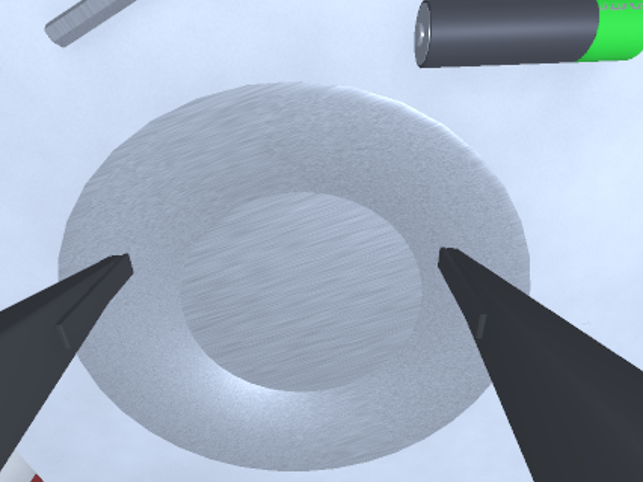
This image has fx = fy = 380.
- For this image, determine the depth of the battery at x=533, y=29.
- ~10.2 cm
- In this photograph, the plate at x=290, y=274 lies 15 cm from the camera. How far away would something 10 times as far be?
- 150 cm
